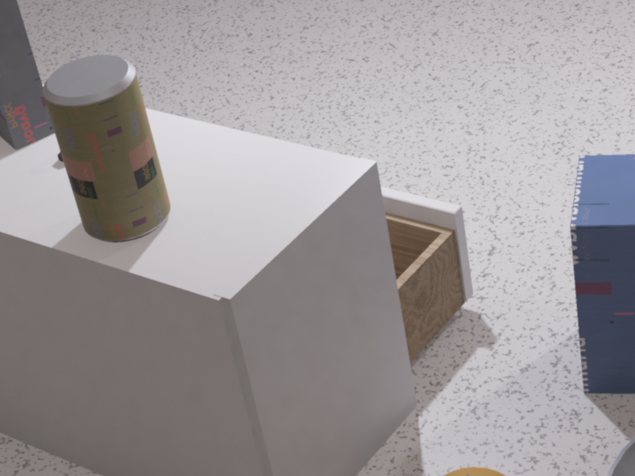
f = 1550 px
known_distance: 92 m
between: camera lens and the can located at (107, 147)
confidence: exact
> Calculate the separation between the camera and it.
I think there's been a mix-up: it looks like 1.072 m, not 92 m.
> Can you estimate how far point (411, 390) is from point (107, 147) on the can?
0.356 m
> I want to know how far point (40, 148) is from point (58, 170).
0.044 m
